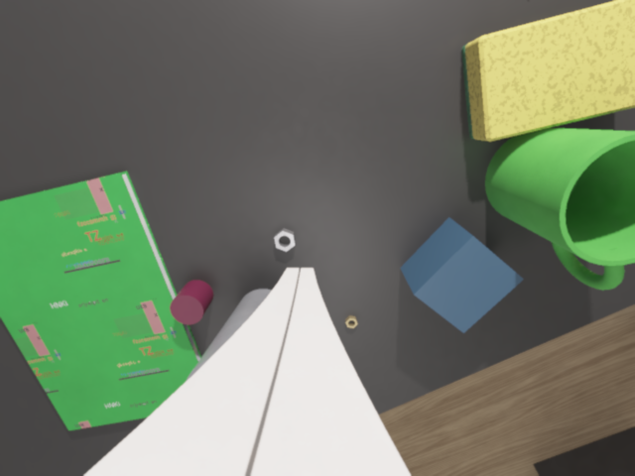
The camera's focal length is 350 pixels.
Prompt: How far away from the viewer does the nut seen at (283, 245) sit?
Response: 0.297 m

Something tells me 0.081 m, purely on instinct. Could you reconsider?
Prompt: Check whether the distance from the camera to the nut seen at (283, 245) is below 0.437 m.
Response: yes

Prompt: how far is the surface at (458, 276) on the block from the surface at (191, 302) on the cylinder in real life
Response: 0.214 m

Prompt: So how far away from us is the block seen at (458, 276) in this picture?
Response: 0.255 m

